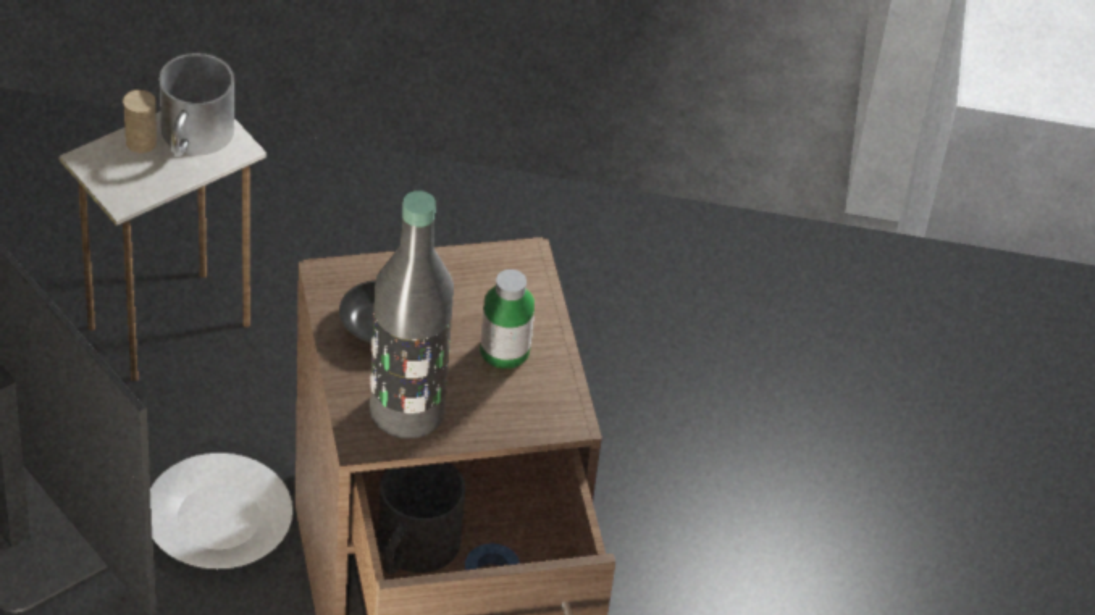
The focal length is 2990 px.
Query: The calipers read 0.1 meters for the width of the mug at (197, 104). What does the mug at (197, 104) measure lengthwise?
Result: approximately 0.14 meters
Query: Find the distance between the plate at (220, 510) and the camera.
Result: approximately 4.28 meters
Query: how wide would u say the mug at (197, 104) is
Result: 0.1 meters
